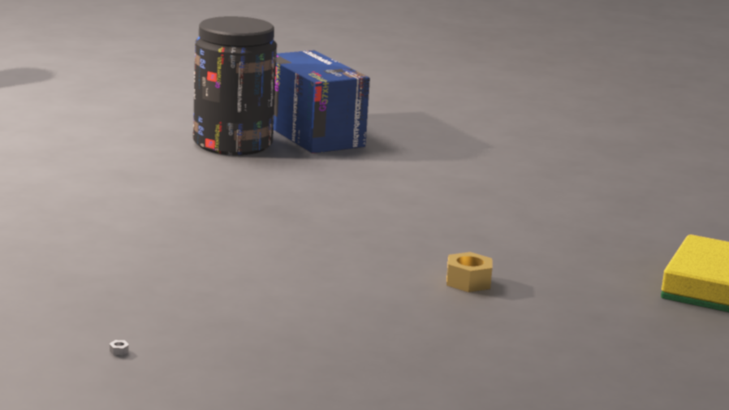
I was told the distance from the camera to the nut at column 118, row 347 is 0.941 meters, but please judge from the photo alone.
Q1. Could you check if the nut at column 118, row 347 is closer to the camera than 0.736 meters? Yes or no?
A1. no

